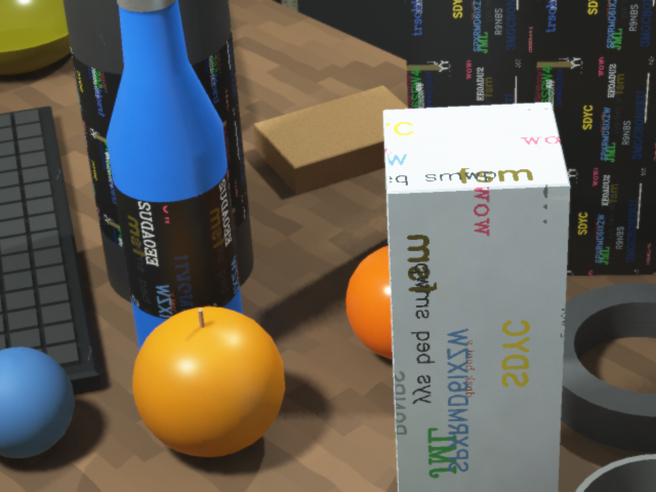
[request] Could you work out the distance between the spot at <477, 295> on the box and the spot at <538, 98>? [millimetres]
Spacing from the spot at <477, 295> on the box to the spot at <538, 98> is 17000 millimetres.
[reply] About 234 millimetres, going by the photo. Is 17000 millimetres a typo?
